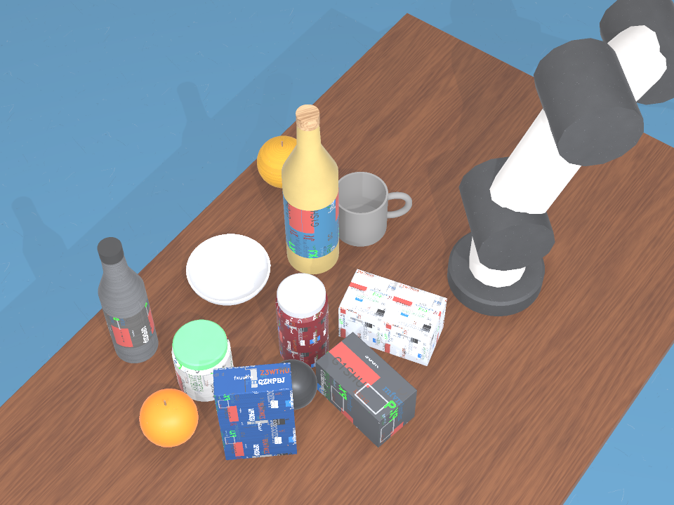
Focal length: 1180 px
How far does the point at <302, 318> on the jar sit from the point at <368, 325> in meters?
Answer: 0.12 meters
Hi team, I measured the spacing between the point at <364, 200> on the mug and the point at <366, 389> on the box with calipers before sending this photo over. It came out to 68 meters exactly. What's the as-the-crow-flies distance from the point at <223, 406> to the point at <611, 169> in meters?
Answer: It's about 0.75 meters.
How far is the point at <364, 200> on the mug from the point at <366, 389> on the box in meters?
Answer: It looks closer to 0.36 meters, so I'd double-check that 68 meters.
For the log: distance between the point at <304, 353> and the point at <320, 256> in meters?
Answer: About 0.16 meters, straight-line.
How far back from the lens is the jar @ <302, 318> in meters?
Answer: Around 1.5 meters.
